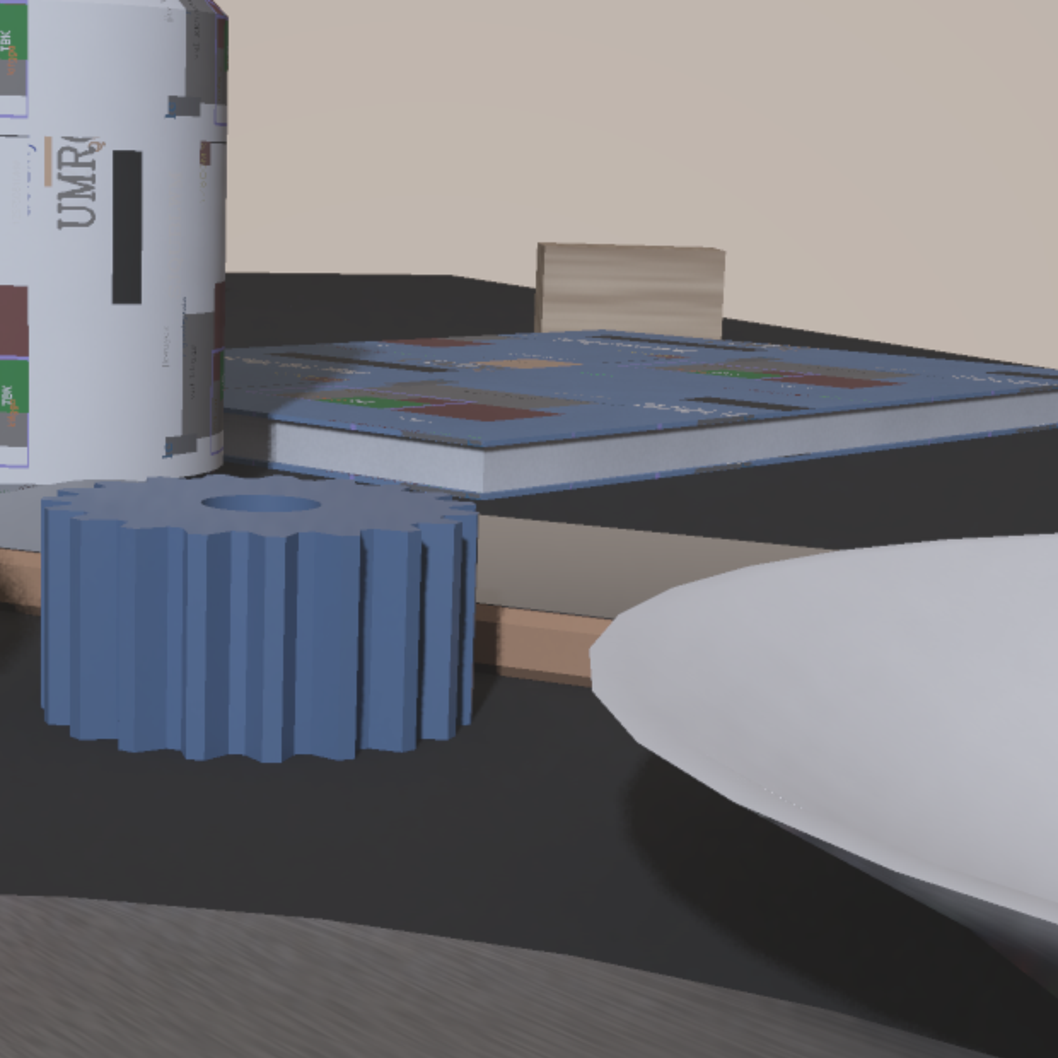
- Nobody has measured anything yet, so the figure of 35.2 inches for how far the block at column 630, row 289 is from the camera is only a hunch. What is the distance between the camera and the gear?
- ~9.5 inches
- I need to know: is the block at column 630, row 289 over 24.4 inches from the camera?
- yes
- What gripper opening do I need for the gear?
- ~1.8 inches
